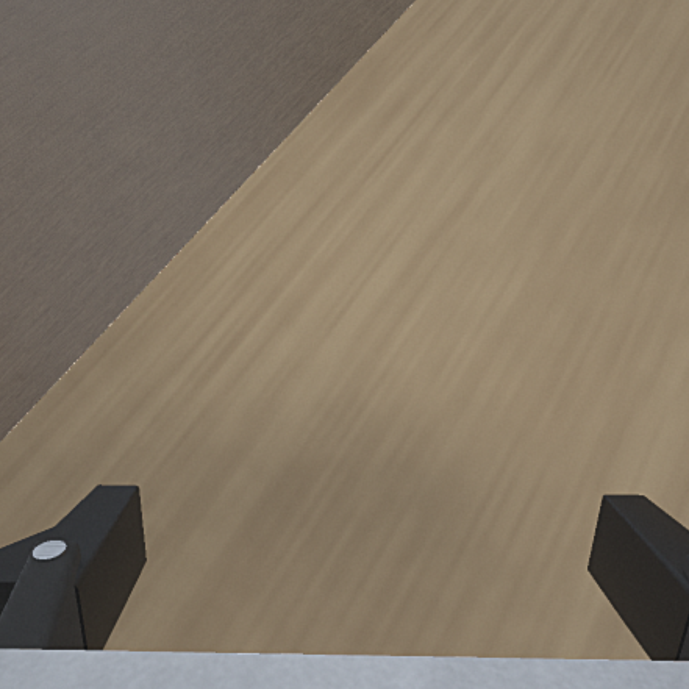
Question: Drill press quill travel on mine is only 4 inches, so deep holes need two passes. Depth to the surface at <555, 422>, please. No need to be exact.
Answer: About 6 inches

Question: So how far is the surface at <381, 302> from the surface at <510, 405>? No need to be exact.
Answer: About 2 inches

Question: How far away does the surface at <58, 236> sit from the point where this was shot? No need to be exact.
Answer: About 60 inches

